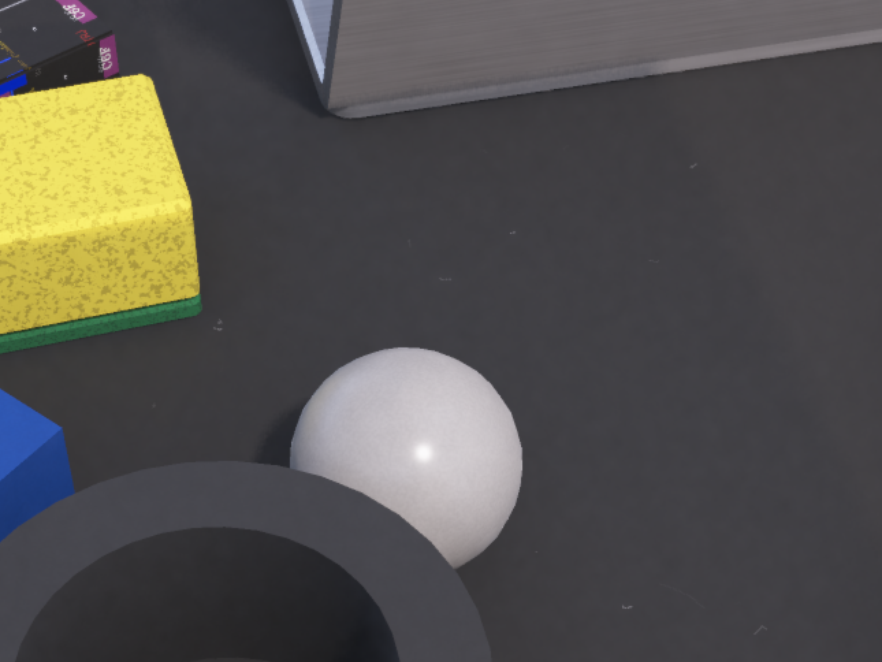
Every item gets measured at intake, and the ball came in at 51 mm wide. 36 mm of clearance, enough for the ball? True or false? False
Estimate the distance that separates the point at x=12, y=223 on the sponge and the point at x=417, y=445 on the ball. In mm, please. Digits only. 128
